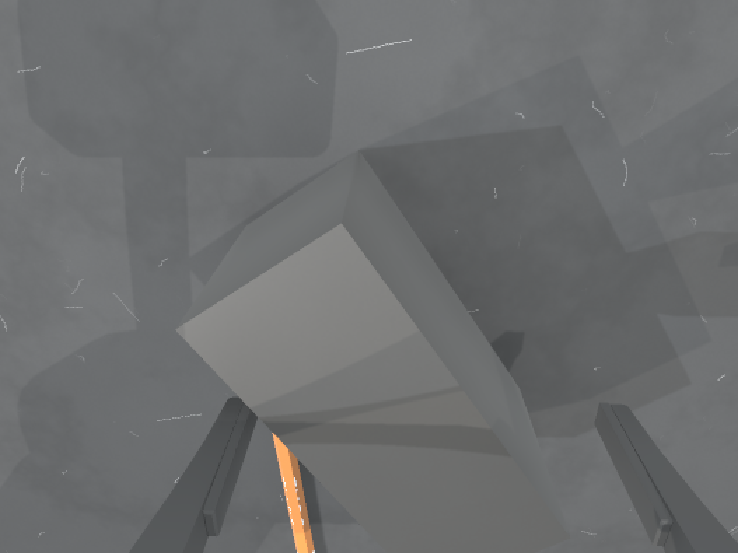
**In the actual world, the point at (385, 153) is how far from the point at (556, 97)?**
The point at (385, 153) and the point at (556, 97) are 5.2 cm apart.

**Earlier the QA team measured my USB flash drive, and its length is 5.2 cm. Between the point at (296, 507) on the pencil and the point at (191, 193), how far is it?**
The Euclidean distance from the point at (296, 507) on the pencil to the point at (191, 193) measures 13.1 cm.

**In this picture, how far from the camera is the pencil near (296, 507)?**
The pencil near (296, 507) sits 22.5 cm from the camera.

